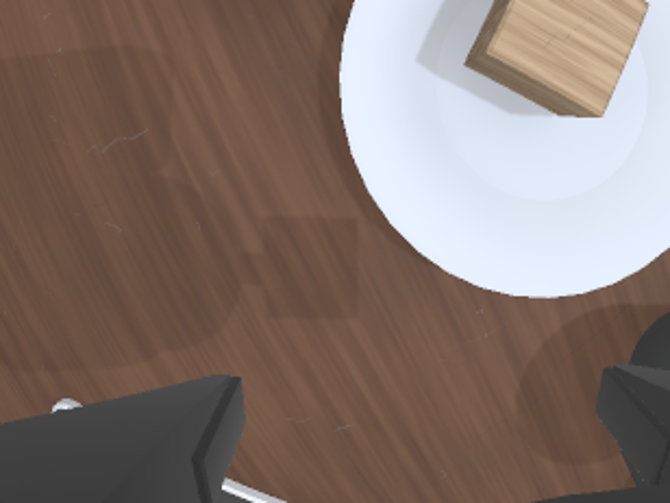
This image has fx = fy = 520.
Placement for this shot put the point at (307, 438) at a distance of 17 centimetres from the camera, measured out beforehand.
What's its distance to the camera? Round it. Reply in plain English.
The point at (307, 438) is at a depth of 17 centimetres.
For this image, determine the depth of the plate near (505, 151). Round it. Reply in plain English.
The camera is separated from the plate near (505, 151) by 14 centimetres.
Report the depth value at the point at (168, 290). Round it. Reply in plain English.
Seen from the camera, the point at (168, 290) lies at a depth of 16 centimetres.
